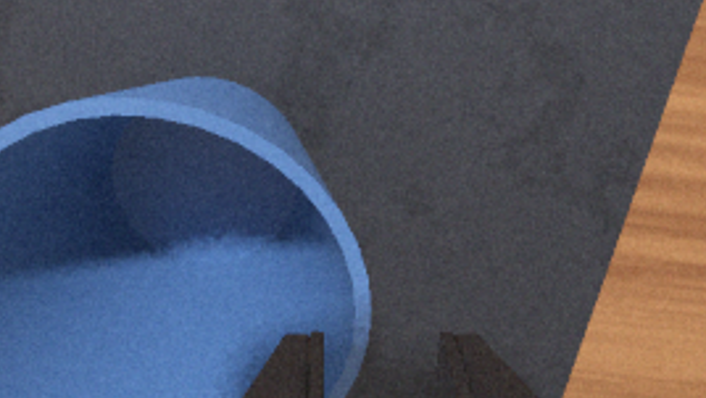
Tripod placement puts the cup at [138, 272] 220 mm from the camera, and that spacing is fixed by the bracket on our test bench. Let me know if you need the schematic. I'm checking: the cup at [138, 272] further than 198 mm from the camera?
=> yes
